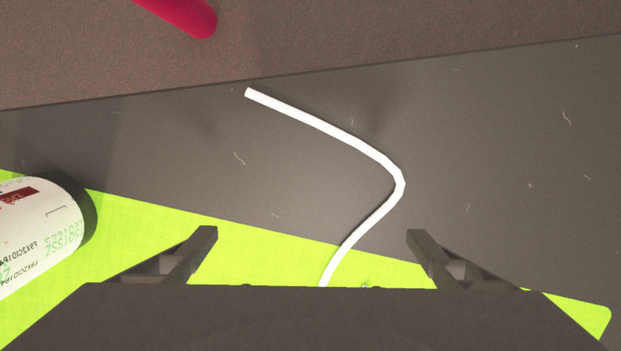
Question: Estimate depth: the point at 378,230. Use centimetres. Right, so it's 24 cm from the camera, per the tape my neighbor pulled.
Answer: 24 cm

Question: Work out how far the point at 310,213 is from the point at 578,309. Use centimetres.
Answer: ~24.2 cm

